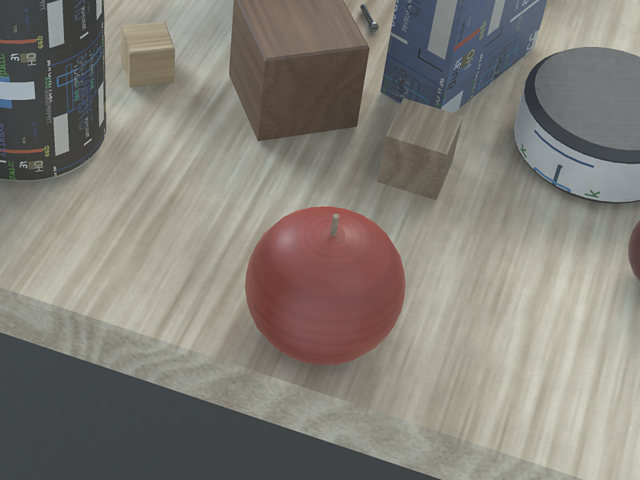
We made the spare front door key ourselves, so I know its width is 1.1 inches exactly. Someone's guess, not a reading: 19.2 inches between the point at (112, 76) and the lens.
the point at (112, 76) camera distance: 26.5 inches.
